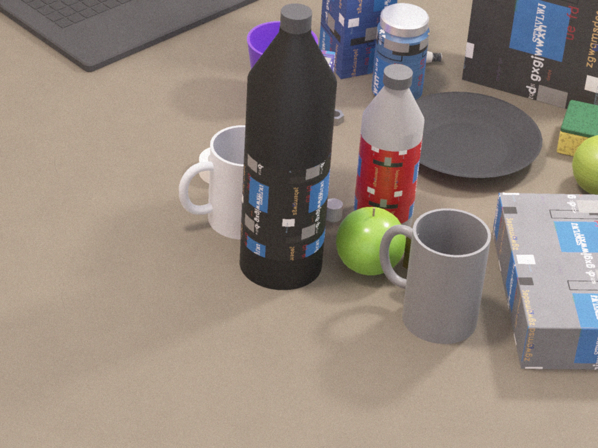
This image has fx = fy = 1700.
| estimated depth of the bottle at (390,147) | 178 centimetres |
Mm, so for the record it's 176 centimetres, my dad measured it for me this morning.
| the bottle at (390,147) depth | 176 centimetres |
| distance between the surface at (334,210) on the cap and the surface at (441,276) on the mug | 22 centimetres |
